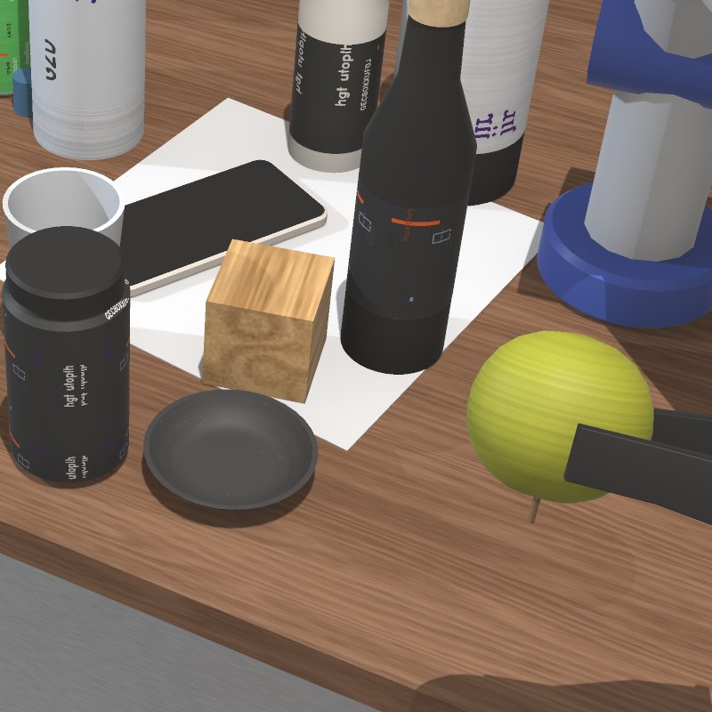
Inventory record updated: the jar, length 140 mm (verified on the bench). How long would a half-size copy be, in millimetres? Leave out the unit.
70

